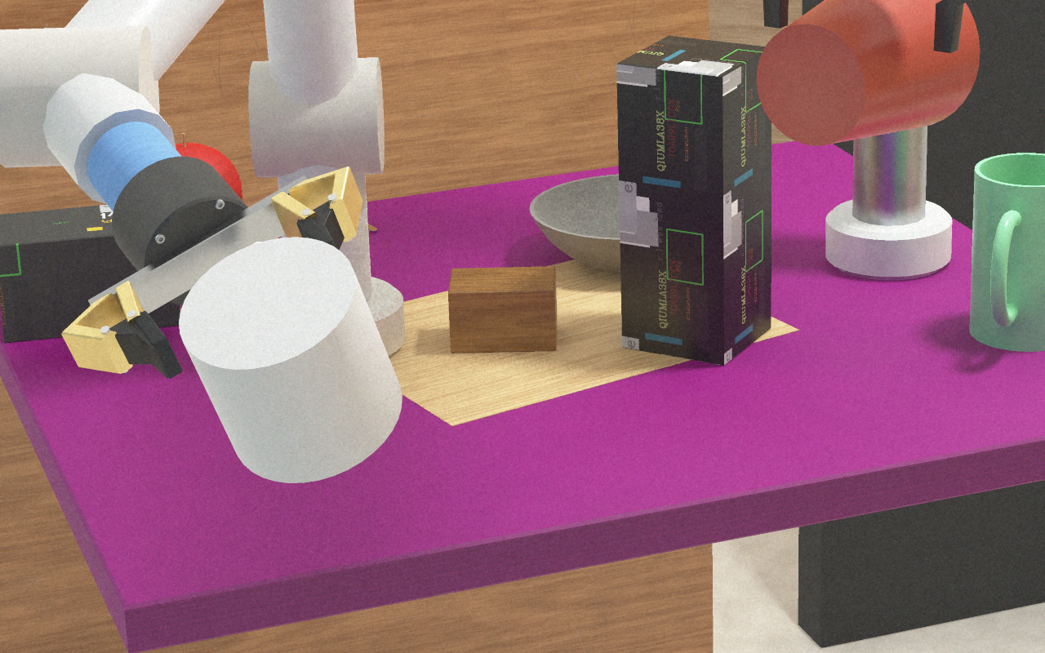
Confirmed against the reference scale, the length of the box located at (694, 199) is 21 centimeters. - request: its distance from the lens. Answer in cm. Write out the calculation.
Physical size = 21.0 cm (from the question)
Edge pixels: (692, 39), (699, 361)
Apparent size = sqrt((699 - 692)^2 + (361 - 39)^2) = 322 px
Focal length ≈ 2650 px
Distance from the camera = focal length * physical size / apparent size = 2650 * 21.0 / 322 = 172.8 cm
